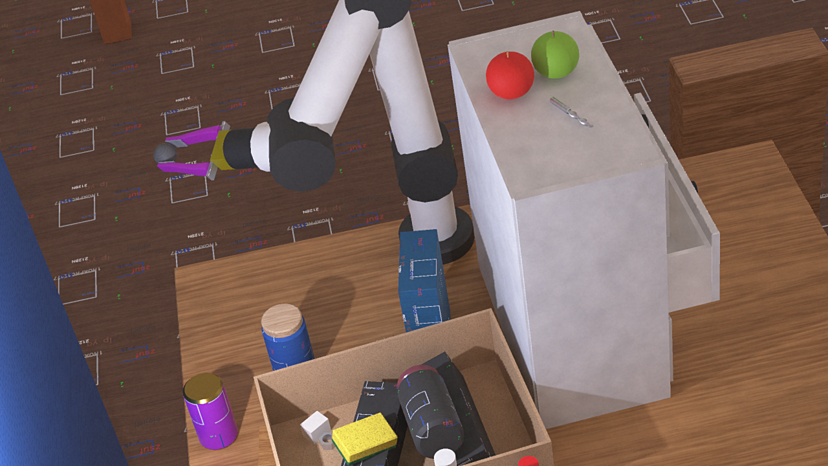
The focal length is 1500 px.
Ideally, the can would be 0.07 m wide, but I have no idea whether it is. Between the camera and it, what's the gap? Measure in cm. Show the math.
Physical size ~ 6.4 cm
Endpoints: (191, 417), (230, 404)
Size in the image = sqrt((230 - 191)**2 + (417 - 404)**2) = 41 px
Distance = focal length * physical size / size in the image = 1500 * 6.4 / 41 = 234.1 cm
